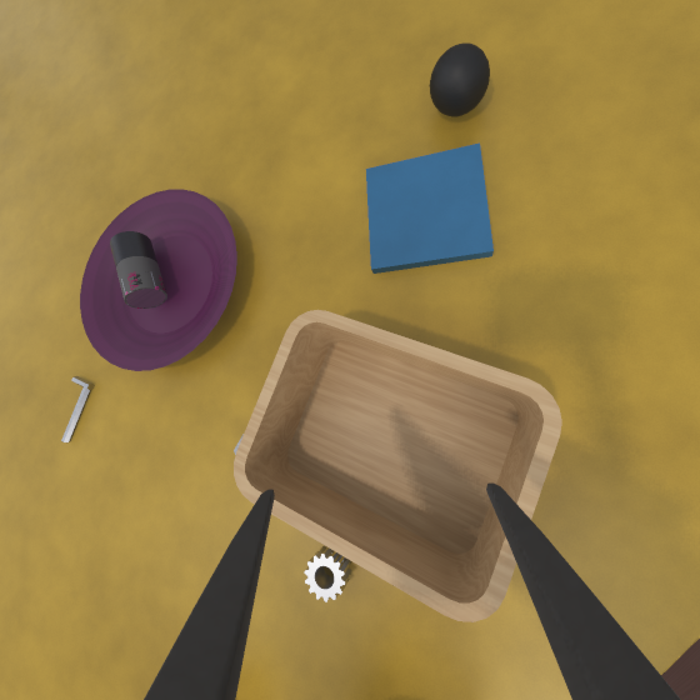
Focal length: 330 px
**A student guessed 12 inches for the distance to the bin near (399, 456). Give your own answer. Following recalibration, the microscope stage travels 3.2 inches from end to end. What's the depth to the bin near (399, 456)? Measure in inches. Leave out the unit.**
9.2

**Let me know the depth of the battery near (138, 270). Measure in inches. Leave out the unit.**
11.2

